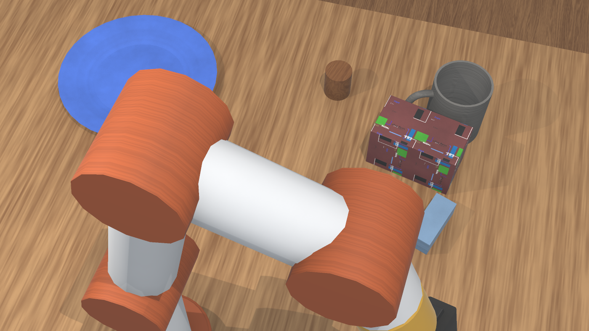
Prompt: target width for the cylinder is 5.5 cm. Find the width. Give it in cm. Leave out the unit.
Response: 3.6

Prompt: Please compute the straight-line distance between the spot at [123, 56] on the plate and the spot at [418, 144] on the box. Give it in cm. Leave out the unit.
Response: 46.2

